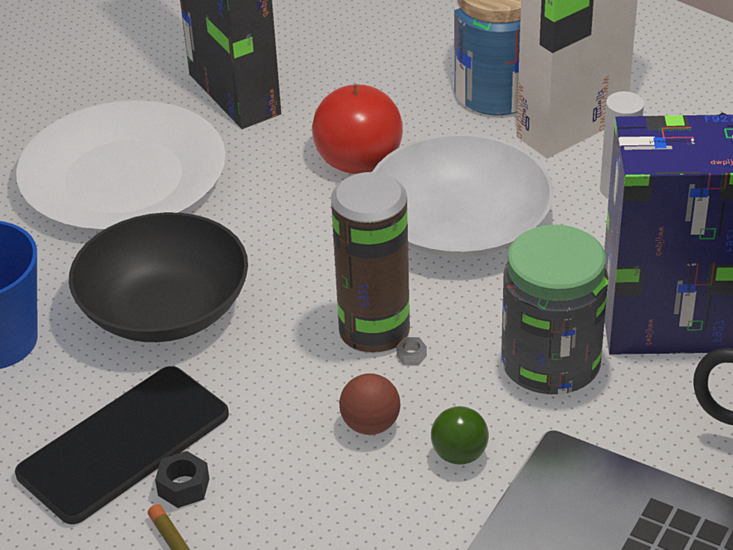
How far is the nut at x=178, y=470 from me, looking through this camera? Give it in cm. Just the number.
113.3
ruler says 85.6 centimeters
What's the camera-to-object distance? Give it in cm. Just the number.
85.6
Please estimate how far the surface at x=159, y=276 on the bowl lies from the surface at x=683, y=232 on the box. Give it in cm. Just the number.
30.9
